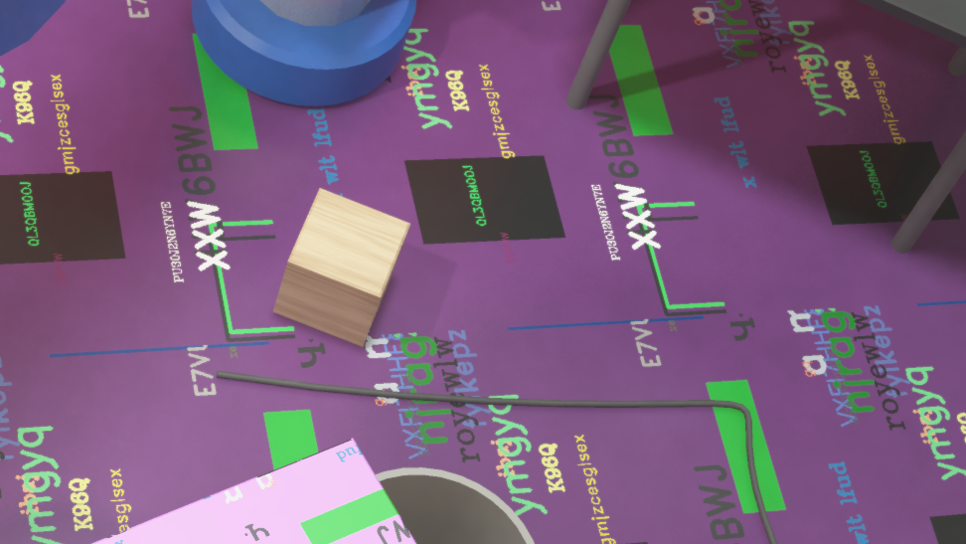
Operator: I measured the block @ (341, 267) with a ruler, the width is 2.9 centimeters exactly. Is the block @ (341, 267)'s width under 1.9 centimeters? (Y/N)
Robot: N.
